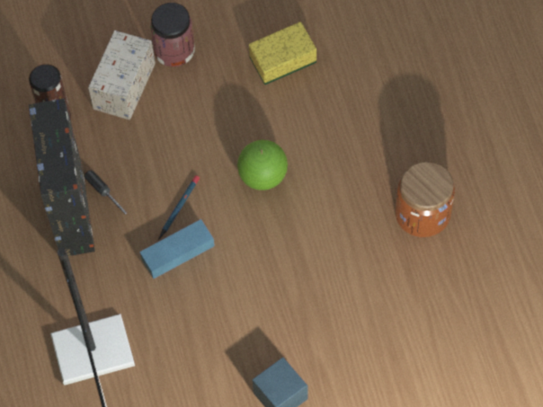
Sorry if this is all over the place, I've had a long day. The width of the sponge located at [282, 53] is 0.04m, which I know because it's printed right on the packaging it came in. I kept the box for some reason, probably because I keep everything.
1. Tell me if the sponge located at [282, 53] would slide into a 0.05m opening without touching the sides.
yep
